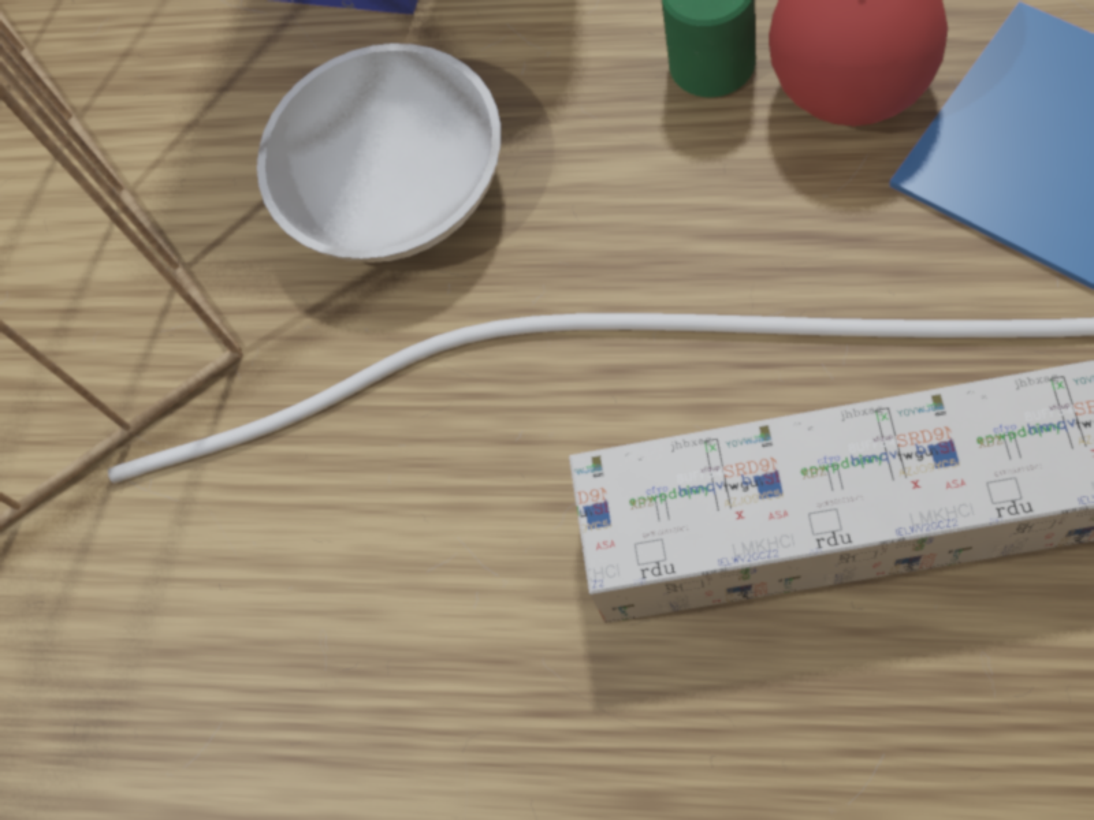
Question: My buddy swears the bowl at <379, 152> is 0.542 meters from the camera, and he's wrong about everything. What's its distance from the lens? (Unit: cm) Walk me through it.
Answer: Physical size ≈ 9.1 cm
Opposite edges: (259, 153), (498, 153)
Size in pixels = 498 - 259 = 239 px
Focal length ≈ 1310 px
Depth = focal length * physical size / size in pixels = 1310 * 9.1 / 239 = 49.9 cm
